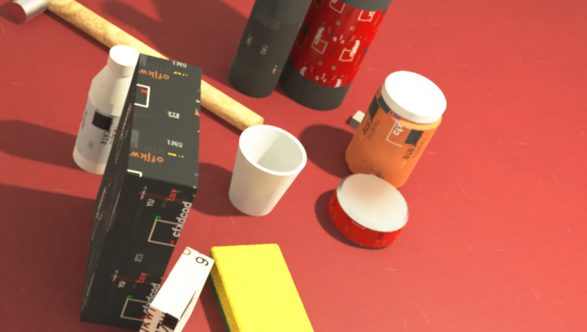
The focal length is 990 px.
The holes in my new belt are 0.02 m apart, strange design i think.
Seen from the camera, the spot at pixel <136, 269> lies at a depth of 0.83 m.
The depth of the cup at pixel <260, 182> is 1.01 m.
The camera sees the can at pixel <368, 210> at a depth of 1.06 m.
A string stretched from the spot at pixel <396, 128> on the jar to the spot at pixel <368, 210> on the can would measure 0.1 m.
